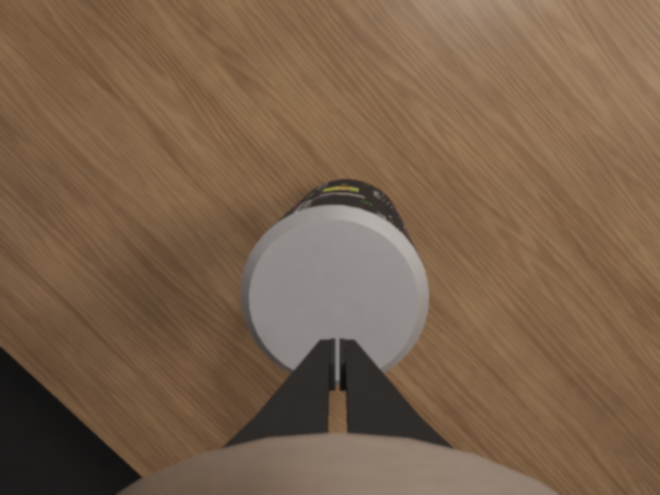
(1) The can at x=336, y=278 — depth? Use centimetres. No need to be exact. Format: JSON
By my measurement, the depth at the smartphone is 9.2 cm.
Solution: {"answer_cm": 16}
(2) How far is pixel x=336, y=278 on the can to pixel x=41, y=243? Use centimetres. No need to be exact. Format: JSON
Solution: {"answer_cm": 23}
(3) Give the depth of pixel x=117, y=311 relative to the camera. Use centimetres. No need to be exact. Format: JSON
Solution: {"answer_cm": 30}
